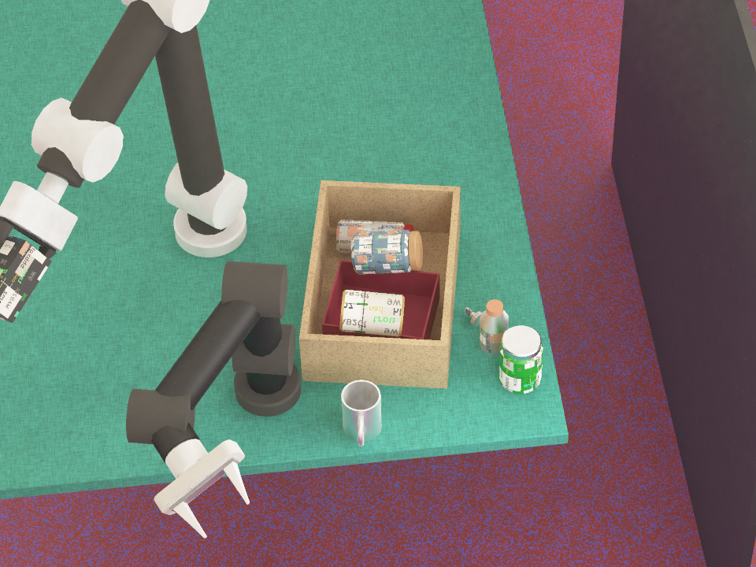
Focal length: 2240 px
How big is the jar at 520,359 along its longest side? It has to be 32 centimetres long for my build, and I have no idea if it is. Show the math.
Distance: about 394.3 cm
Opposite edges: (519, 393), (521, 325)
Apparent size = sqrt((521 - 519)^2 + (393 - 325)^2) = 68 px
Physical size = distance * apparent size / focal length = 394.3 * 68 / 2240 = 12.0 cm
